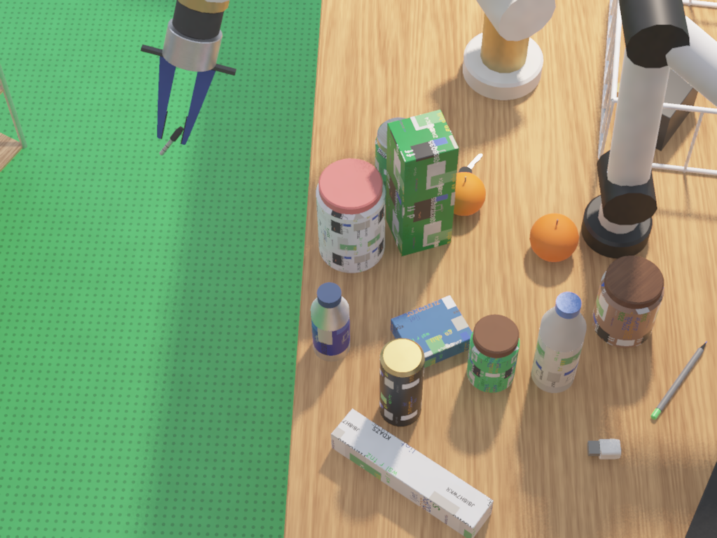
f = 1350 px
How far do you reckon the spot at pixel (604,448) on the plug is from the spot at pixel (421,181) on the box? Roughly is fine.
Roughly 0.4 meters

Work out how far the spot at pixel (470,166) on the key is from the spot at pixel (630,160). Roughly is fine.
Roughly 0.3 meters

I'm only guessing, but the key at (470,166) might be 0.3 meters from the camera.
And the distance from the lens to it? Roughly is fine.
Roughly 1.9 meters

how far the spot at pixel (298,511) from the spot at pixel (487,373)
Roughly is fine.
Roughly 0.3 meters

